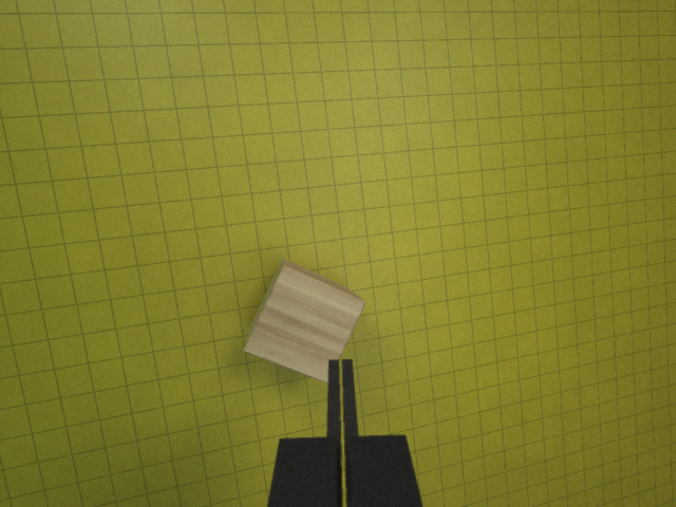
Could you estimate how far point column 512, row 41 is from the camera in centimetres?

Around 28.5 cm

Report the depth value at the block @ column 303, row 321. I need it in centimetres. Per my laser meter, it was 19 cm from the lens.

19 cm

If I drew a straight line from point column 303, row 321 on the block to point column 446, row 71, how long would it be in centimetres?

Around 22.7 cm

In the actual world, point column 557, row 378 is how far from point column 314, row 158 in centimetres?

Around 29.7 cm

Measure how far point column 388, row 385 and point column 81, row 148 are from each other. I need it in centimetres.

Around 28.5 cm

